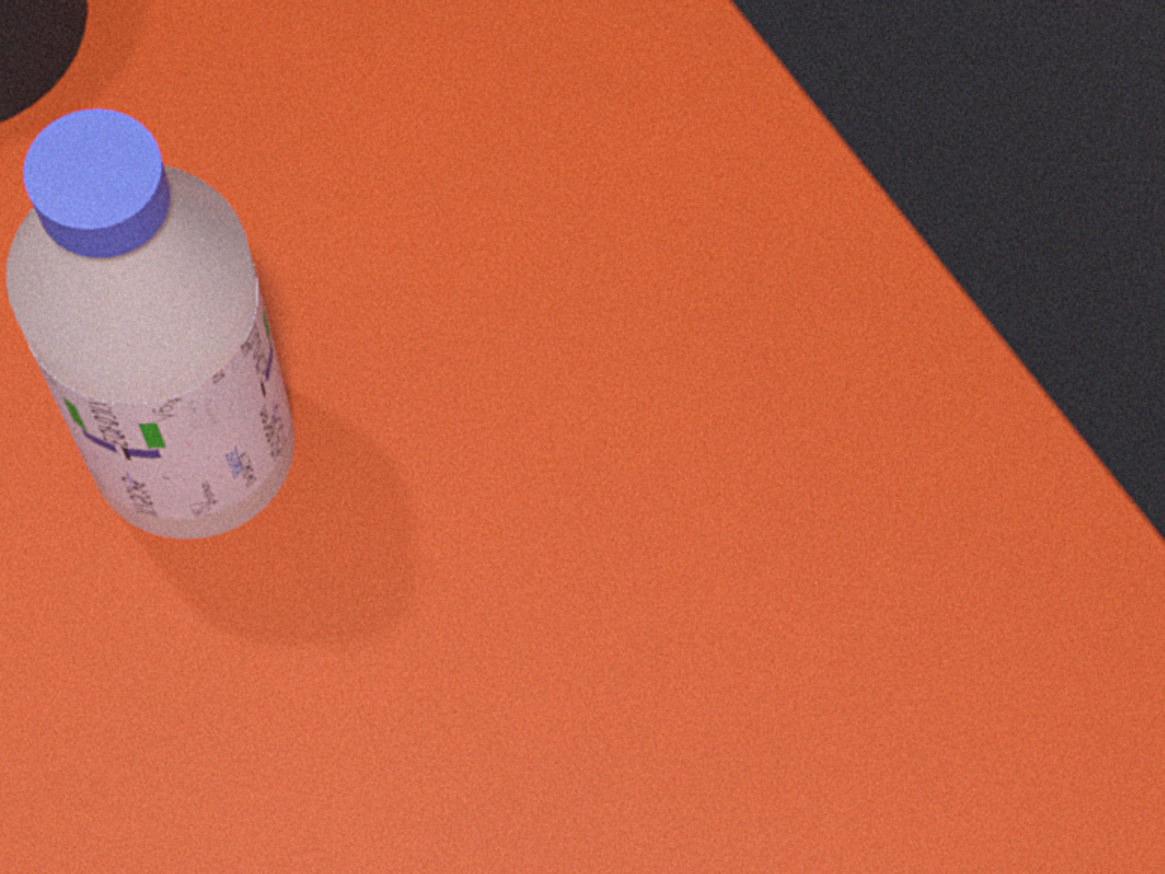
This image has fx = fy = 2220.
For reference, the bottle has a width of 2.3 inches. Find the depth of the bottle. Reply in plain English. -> In camera coordinates, the bottle has a depth of 21.2 inches.
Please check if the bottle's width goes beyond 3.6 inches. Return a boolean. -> false
